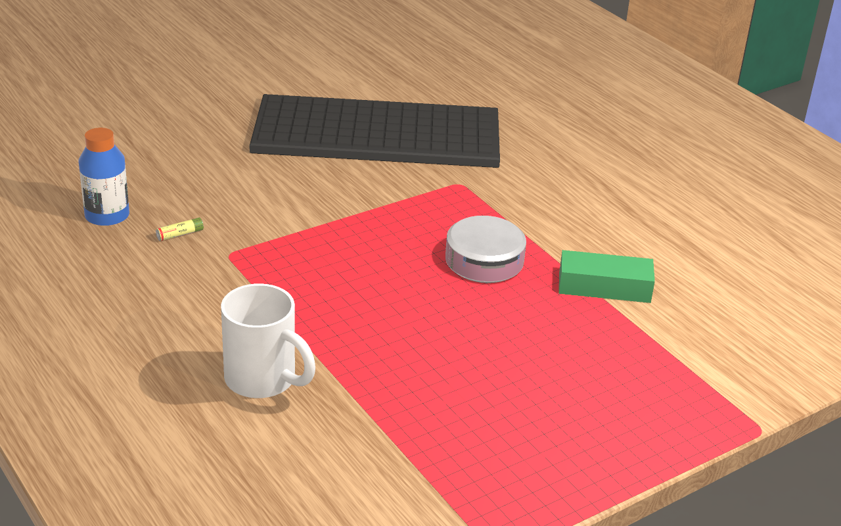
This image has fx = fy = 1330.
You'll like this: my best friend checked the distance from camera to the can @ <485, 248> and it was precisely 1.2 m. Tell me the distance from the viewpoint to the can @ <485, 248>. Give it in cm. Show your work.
Distance from the camera ≈ 120.0 cm (your figure)
No estimate is needed, so the answer is 120.0 cm.
